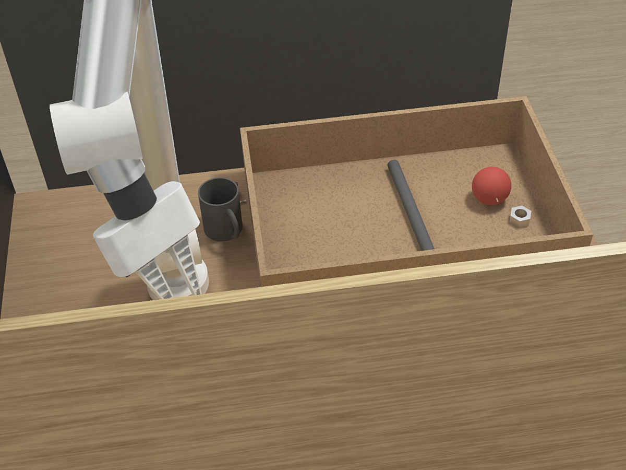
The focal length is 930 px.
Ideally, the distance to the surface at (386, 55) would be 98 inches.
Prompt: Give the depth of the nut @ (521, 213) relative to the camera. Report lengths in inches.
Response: 72.8 inches

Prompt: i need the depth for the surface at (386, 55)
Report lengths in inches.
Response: 88.2 inches

